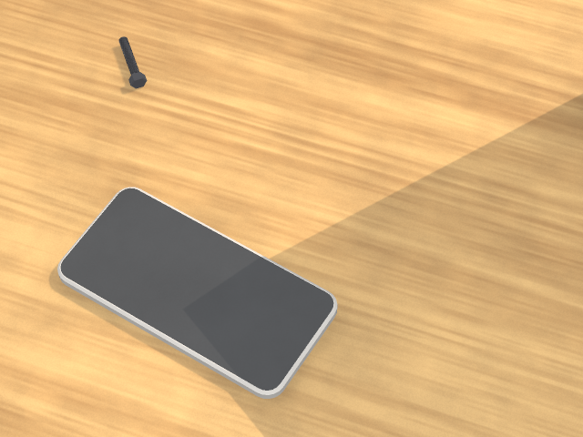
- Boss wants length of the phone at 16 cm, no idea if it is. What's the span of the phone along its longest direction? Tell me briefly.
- Maybe 15.3 cm.
